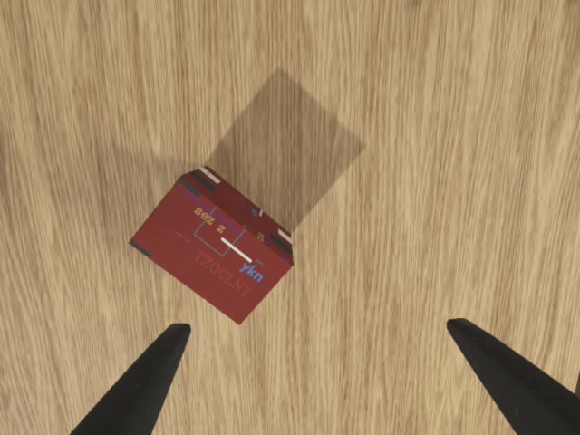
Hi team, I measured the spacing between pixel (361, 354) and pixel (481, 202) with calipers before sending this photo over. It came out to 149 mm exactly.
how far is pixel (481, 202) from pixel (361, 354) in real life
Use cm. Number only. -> 14.9
